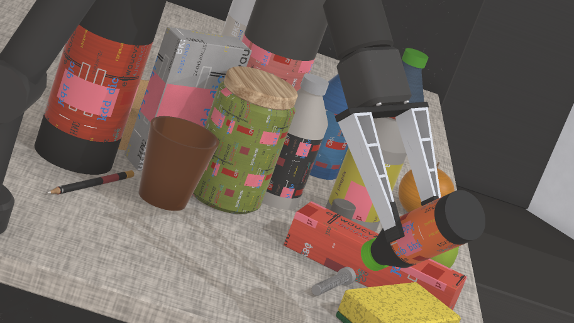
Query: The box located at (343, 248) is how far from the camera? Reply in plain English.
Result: About 1.62 m.
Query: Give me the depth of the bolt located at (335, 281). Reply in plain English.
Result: About 1.57 m from the camera.
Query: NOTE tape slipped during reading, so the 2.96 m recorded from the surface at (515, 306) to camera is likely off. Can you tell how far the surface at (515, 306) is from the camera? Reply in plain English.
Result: About 3.2 m.
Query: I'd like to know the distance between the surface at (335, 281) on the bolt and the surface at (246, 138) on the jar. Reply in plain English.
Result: approx 0.19 m
